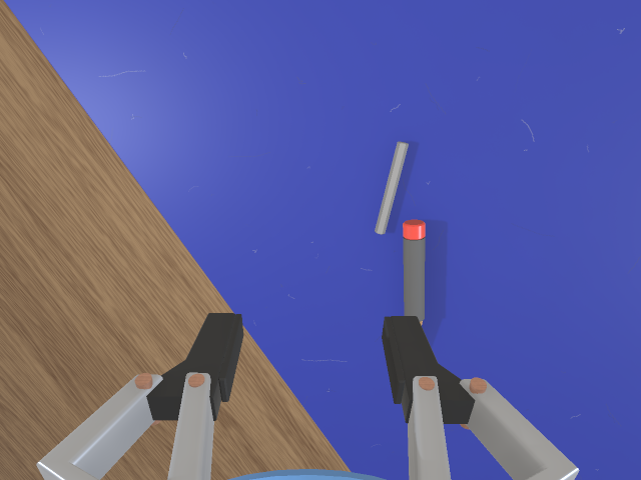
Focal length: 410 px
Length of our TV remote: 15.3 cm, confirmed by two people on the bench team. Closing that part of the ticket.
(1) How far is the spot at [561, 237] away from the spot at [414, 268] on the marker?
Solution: 10.4 cm.
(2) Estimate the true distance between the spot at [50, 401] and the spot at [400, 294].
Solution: 190.3 cm.
